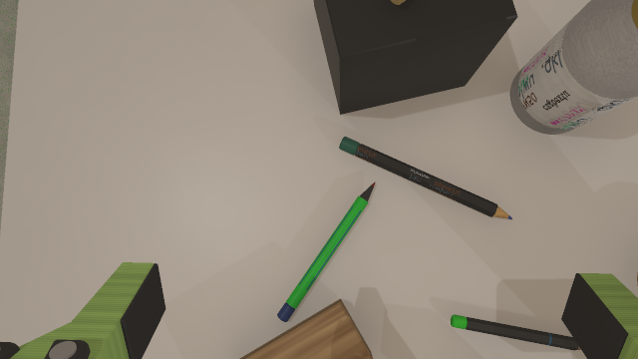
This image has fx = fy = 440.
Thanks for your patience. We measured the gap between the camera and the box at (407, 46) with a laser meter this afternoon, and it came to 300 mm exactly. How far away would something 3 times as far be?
900 mm
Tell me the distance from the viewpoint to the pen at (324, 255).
391 mm
